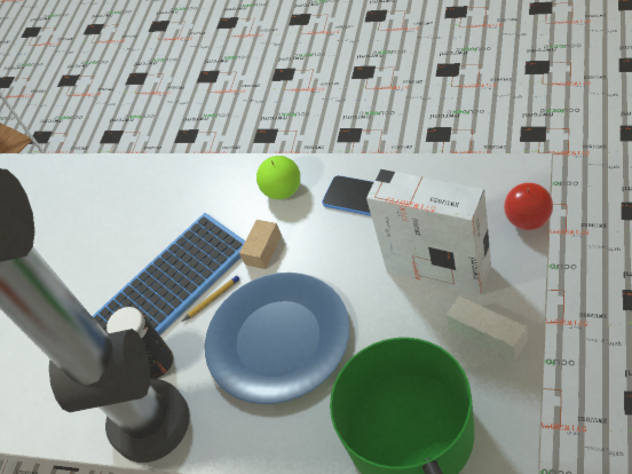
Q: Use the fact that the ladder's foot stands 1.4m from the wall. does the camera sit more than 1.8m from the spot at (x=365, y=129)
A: yep
